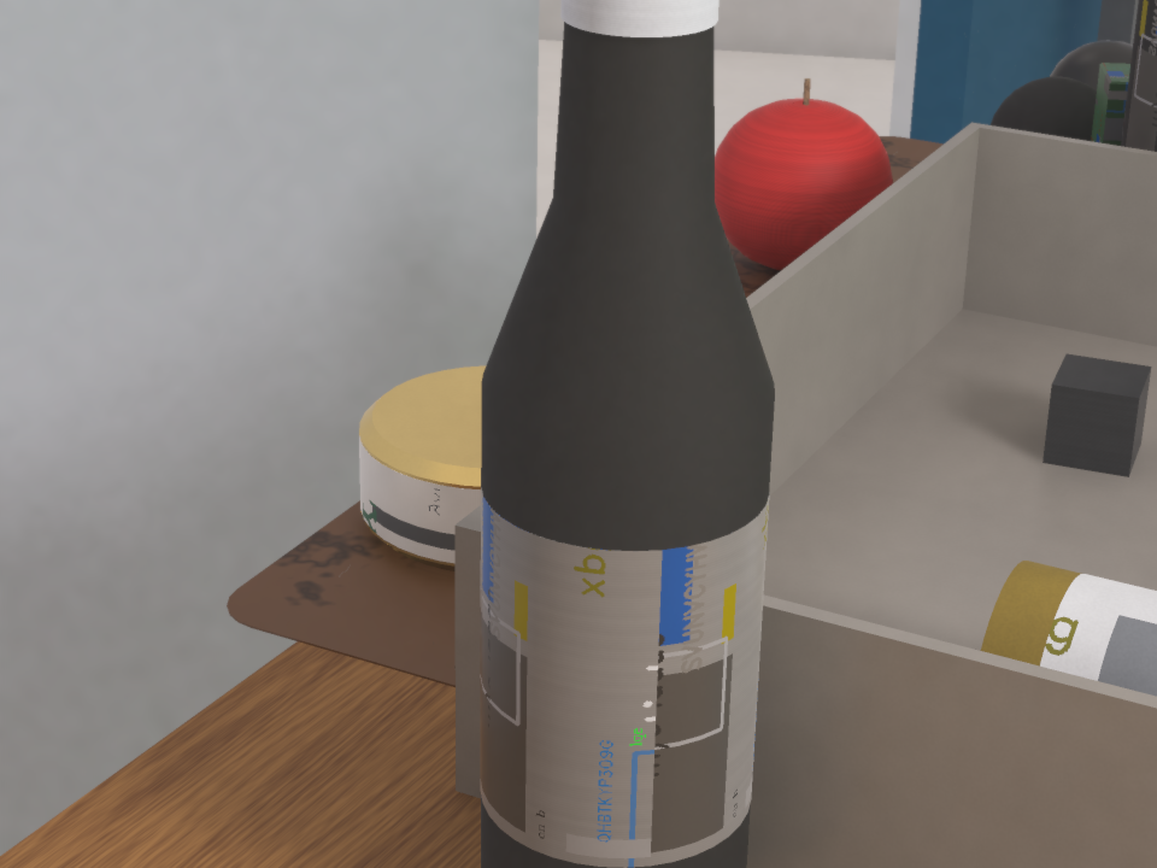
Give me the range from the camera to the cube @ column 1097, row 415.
74.1 centimetres
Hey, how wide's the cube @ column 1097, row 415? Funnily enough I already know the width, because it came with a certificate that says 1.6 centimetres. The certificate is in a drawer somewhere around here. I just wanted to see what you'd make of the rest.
1.6 centimetres
